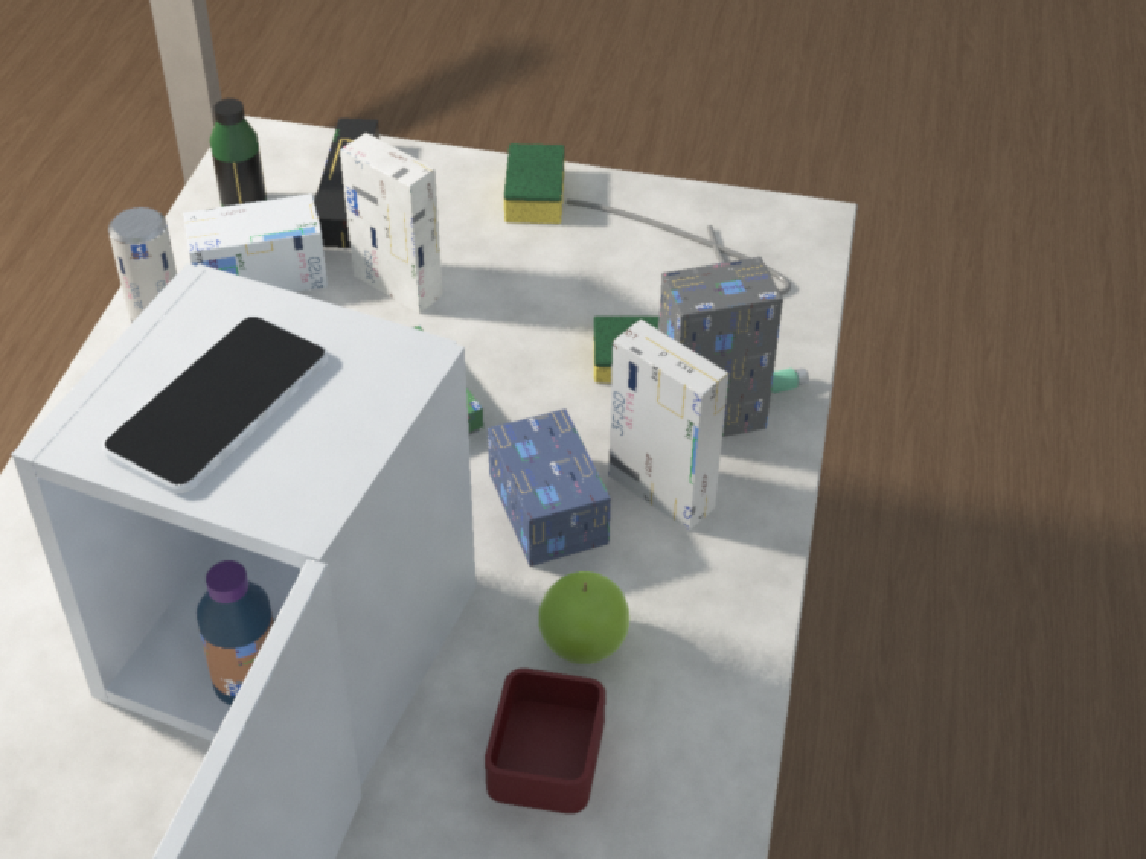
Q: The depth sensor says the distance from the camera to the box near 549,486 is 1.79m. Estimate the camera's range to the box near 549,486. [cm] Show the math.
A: Depth ≈ 179.0 cm, as given
No estimate is needed, so the answer is 179.0 cm.
